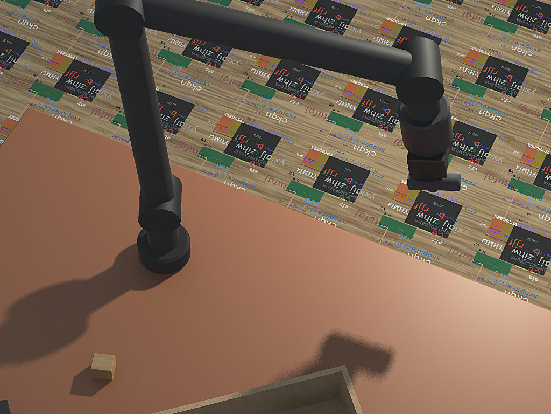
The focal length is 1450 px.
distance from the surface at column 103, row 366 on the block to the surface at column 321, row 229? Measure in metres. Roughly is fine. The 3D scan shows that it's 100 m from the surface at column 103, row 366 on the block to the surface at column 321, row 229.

Roughly 0.4 m. The 100 m figure must have the wrong number or unit.

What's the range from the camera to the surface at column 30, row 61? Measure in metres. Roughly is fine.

3.2 m

